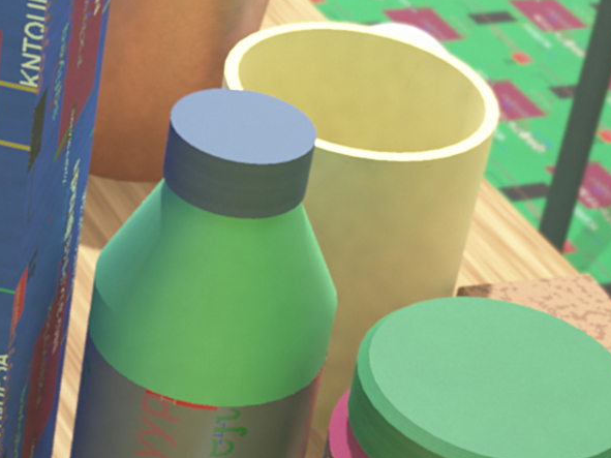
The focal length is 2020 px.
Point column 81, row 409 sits 17.3 in from the camera.
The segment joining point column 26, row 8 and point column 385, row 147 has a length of 9 in.
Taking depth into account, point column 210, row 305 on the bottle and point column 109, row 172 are 8.9 in apart.
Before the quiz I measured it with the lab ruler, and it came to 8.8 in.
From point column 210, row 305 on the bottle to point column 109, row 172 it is 8.8 in.
